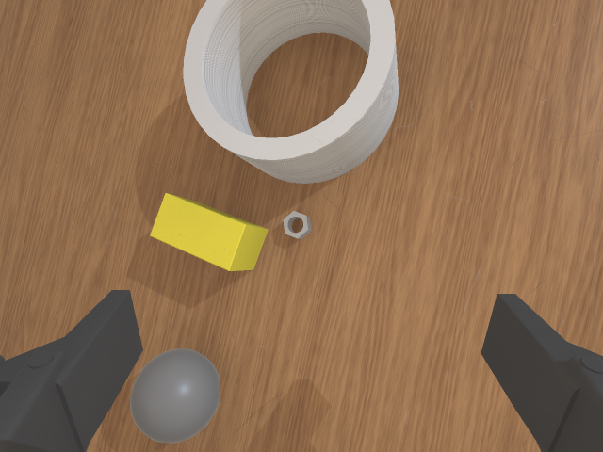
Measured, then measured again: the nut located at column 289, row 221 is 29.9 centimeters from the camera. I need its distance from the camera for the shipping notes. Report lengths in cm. 29.9 centimeters
